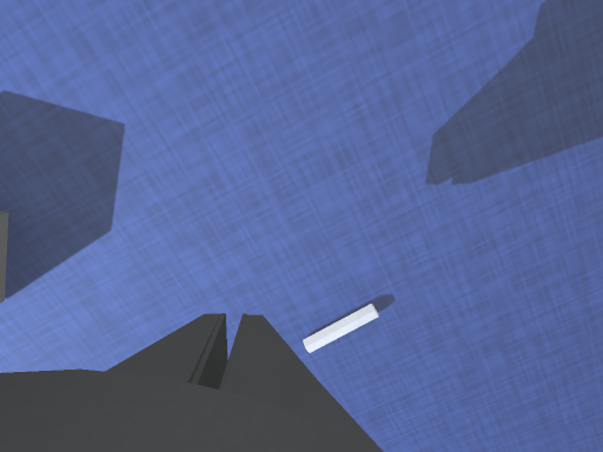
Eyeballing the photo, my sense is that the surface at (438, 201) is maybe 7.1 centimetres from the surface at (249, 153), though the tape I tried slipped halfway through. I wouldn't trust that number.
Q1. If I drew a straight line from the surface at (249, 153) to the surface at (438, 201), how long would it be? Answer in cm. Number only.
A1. 8

